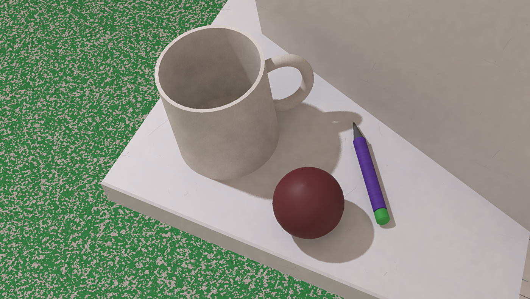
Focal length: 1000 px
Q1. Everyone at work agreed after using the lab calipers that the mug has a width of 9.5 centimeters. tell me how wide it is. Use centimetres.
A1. 9.5 centimeters

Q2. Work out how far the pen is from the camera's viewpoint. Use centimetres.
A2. 62.6 centimeters

